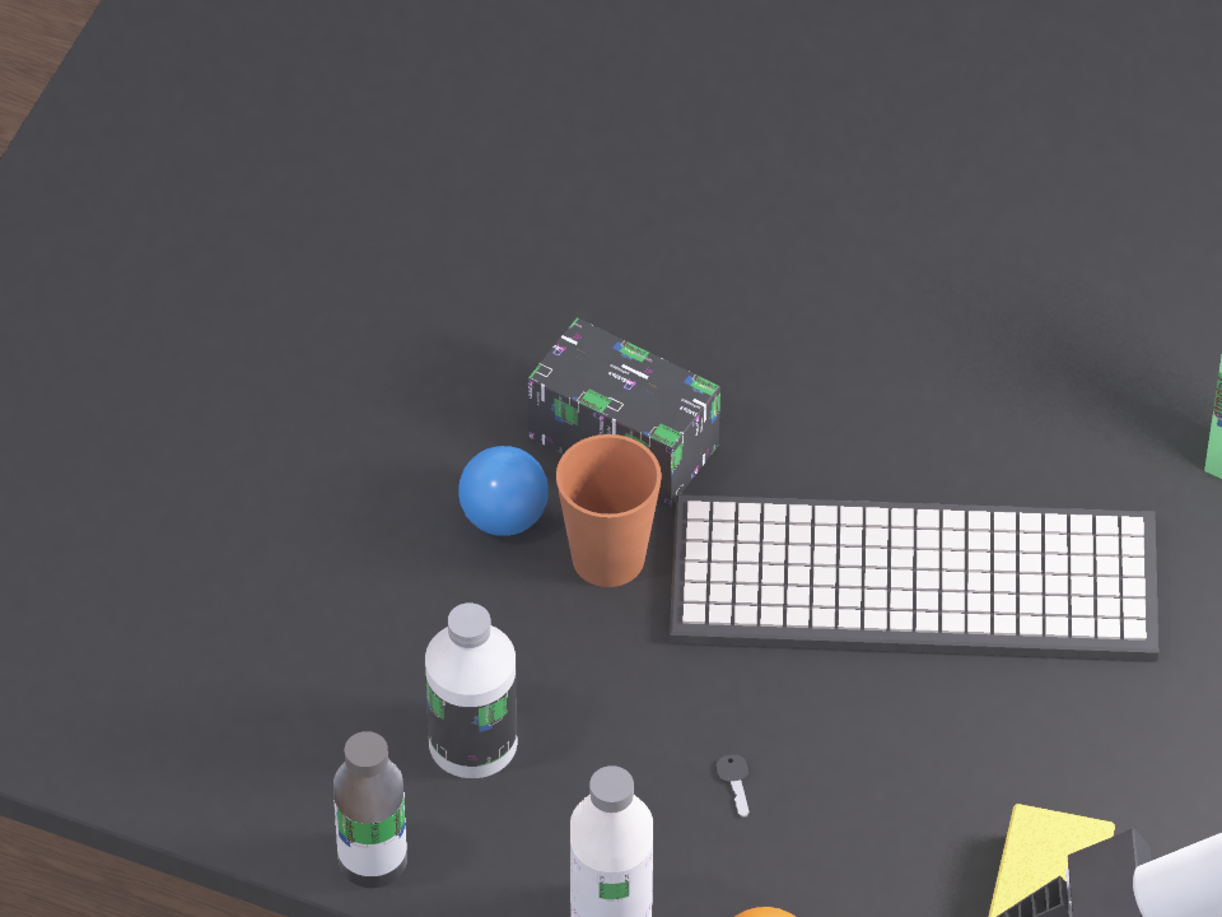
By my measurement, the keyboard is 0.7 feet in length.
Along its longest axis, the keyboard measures 0.7 feet.
